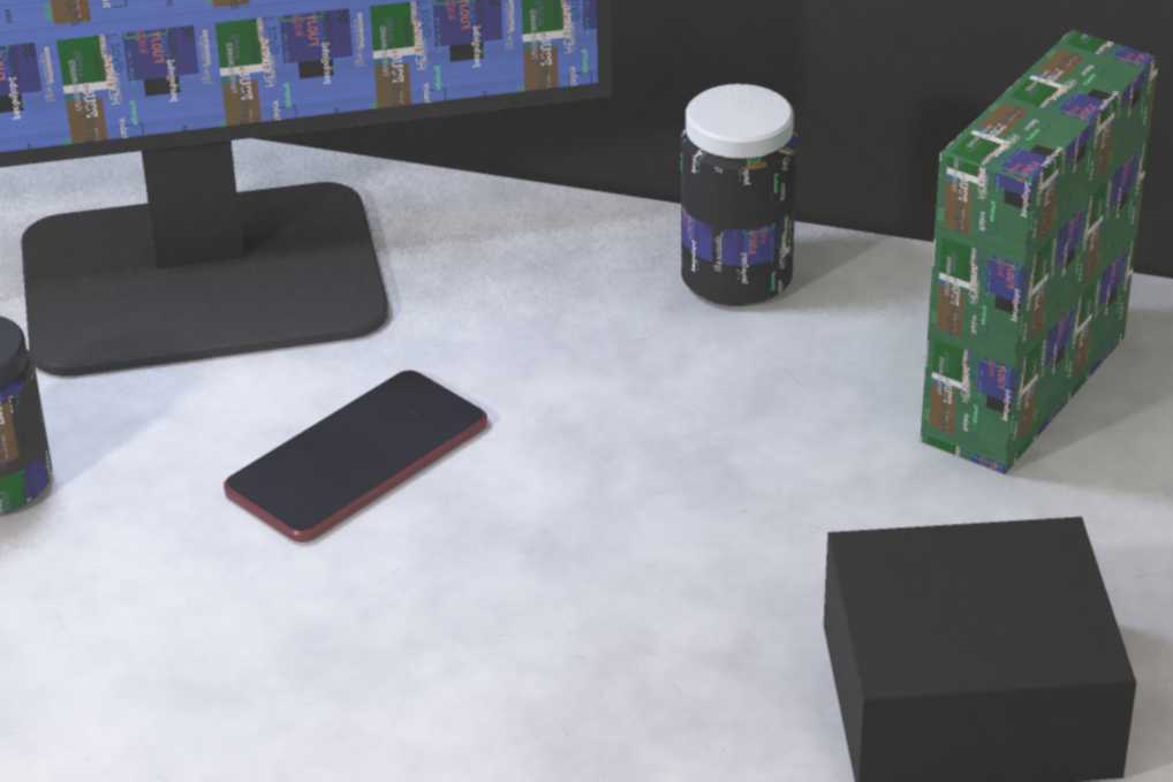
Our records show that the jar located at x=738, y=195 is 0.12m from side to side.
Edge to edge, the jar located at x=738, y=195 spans 0.12m.
